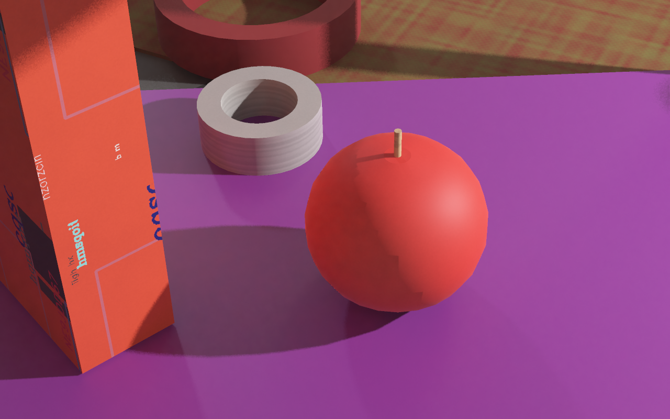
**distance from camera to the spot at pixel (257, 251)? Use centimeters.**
45.6 cm

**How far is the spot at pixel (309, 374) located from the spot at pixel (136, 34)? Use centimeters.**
25.4 cm

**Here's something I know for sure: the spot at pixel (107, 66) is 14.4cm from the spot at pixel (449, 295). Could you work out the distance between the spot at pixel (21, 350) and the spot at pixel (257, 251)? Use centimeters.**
9.4 cm

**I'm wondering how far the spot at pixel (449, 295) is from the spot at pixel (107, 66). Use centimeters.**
14.4 cm

